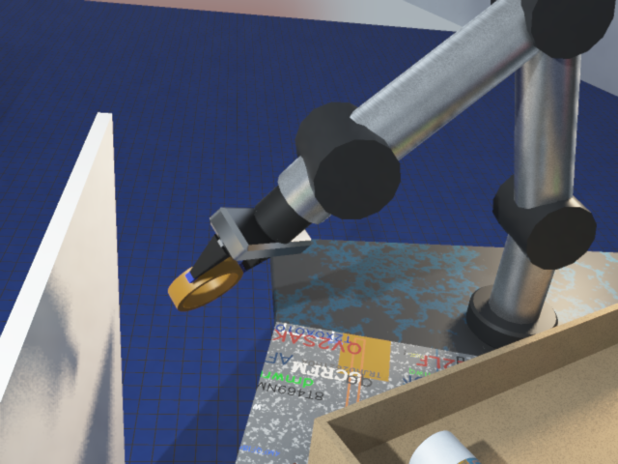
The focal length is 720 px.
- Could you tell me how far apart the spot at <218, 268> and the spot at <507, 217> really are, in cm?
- I'd say 37.6 centimeters.
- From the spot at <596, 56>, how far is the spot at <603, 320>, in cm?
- Somewhere around 381.8 centimeters.
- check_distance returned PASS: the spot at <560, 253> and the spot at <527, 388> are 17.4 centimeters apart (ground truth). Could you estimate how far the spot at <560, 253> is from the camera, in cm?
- The depth is 90.1 centimeters.
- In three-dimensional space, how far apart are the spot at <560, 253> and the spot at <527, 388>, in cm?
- 17.4 centimeters, going by the figure you gave.
